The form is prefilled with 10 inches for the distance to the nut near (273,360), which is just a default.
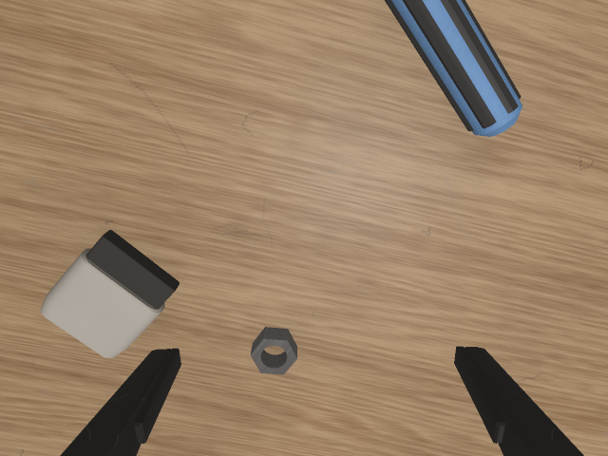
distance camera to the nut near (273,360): 7 inches
